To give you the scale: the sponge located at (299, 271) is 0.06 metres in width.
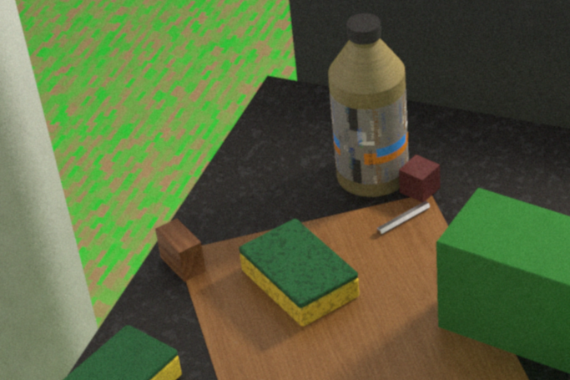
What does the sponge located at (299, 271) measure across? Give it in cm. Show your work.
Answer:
Physical size = 6.0 cm (from the question)
There's nothing to calculate: the width is 6.0 cm.
